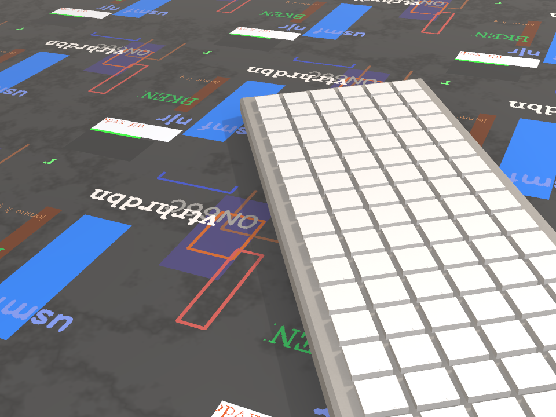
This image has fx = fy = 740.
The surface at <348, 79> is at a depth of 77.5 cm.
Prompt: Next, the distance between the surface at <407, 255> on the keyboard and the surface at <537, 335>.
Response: approx. 9.8 cm

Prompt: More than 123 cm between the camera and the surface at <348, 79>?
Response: nope

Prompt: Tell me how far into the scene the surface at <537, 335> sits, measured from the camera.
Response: approx. 40.1 cm

